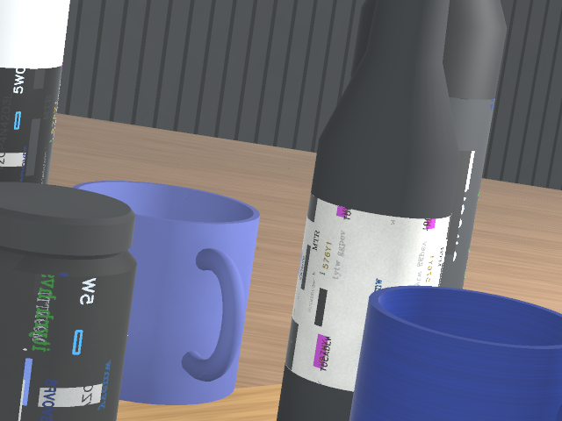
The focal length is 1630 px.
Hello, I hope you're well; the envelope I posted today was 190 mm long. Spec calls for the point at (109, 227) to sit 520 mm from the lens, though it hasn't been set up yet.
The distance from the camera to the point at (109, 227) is 584 mm.
